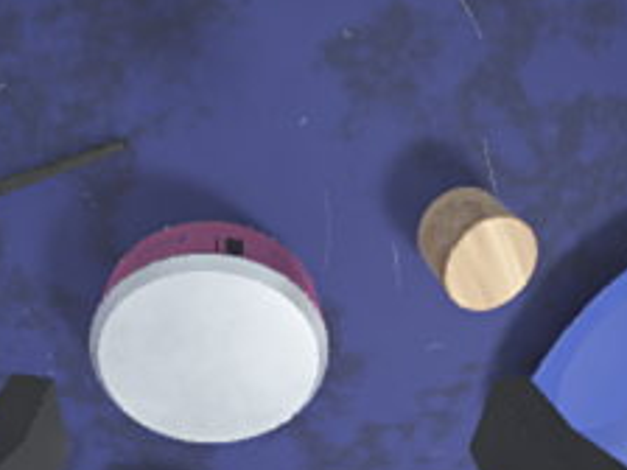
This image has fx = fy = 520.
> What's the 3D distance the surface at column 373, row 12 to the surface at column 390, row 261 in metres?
Approximately 0.096 m
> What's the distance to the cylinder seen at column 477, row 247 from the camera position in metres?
Approximately 0.175 m
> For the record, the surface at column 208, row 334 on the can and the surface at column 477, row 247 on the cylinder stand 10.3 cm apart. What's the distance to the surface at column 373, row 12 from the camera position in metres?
Approximately 0.18 m
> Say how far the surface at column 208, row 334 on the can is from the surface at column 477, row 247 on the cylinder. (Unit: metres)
0.103 m
